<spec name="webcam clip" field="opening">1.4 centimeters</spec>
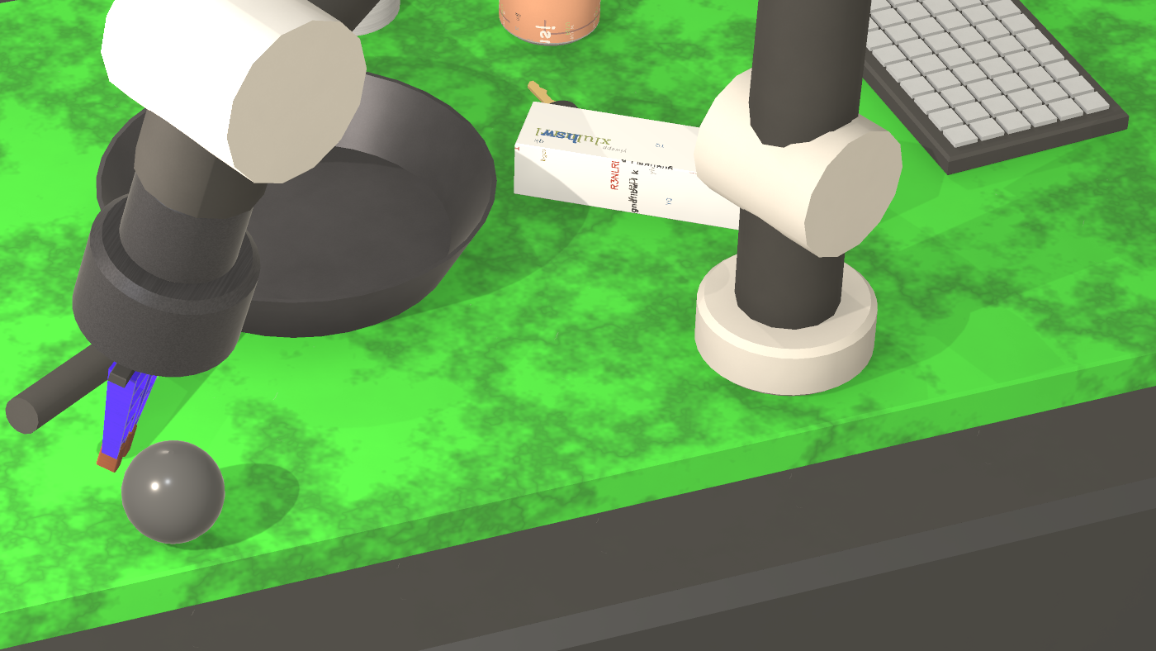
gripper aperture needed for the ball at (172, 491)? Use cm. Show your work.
Depth ≈ 217.7 cm
Edges: (121, 491), (224, 491)
Size in the image = 224 - 121 = 103 px
Focal length ≈ 3990 px
Real size = depth * size in the image / focal length = 217.7 * 103 / 3990 = 5.6 cm
